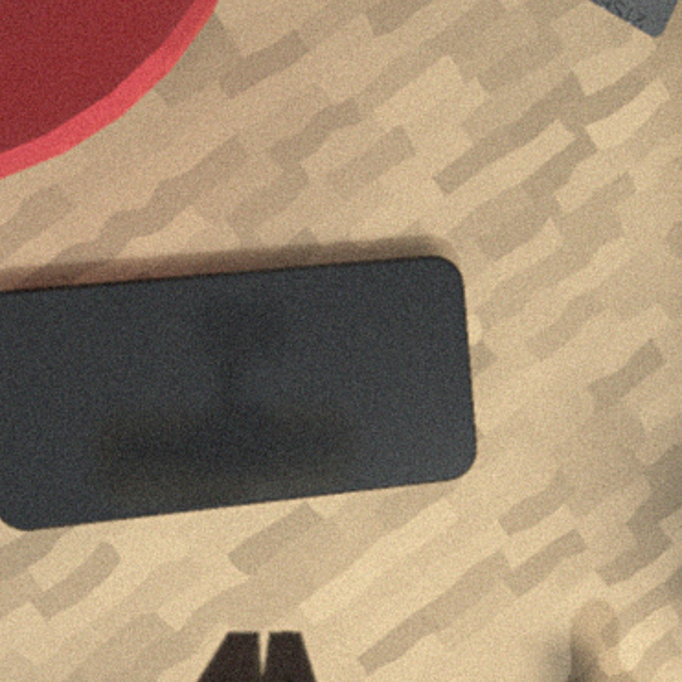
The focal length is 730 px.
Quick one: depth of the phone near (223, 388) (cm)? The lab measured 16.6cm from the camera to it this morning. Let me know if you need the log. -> The depth at the phone near (223, 388) is 16.6cm.
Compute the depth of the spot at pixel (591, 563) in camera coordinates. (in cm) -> Relative to the camera, the spot at pixel (591, 563) sits at a depth of 18.5cm.
